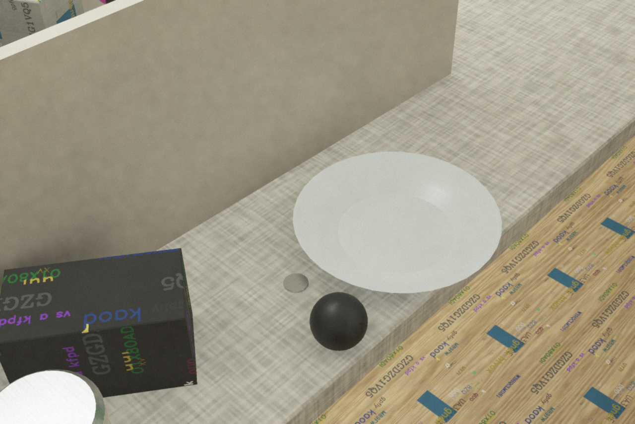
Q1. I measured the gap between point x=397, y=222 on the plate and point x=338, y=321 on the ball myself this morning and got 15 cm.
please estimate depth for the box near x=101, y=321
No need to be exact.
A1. approximately 55 cm

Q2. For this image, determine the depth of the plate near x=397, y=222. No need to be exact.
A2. approximately 71 cm

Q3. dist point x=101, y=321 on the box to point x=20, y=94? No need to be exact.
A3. approximately 15 cm

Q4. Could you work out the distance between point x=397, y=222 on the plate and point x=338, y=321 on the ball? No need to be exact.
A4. 15 cm

